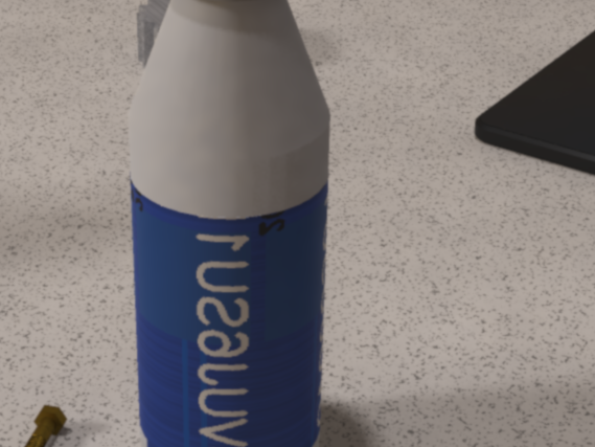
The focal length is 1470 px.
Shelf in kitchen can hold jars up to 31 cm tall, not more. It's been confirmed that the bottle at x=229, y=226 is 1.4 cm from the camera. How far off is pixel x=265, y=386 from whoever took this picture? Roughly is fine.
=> 37 cm
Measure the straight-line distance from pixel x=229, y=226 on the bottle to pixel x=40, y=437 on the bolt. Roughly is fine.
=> 10 cm
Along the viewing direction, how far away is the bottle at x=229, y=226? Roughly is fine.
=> 1.4 cm can't be right. It looks like about 35 cm.
